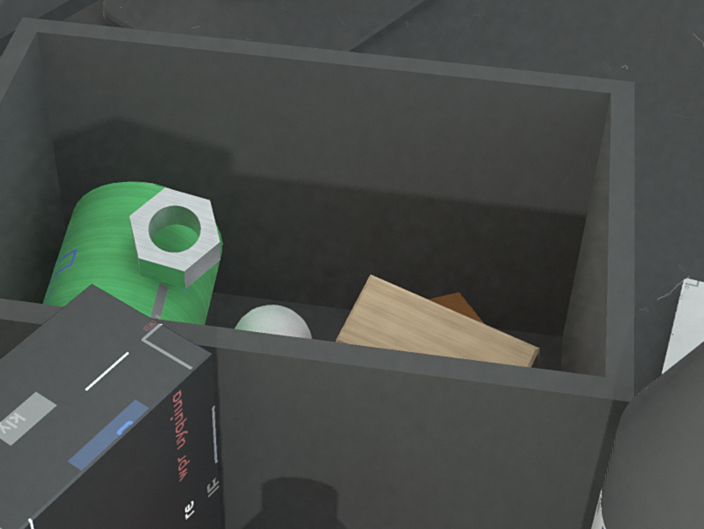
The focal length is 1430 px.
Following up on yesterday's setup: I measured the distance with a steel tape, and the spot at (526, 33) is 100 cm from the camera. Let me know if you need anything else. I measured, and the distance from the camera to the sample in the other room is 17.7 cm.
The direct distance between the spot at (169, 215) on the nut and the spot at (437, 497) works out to 19.1 cm.
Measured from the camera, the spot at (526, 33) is 100 cm away.
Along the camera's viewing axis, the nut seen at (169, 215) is 67.9 cm out.
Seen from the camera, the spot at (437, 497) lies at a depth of 59.6 cm.
